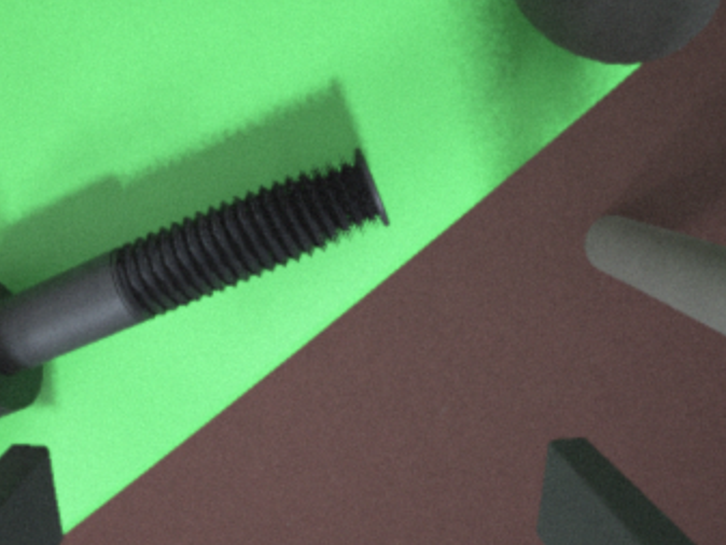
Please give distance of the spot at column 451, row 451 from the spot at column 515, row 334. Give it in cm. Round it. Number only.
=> 22
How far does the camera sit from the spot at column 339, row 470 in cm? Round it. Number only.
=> 103
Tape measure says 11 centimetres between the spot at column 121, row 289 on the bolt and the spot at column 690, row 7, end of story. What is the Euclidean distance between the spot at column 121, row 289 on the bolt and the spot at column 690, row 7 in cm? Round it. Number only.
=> 11
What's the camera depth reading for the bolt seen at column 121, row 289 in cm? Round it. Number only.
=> 11
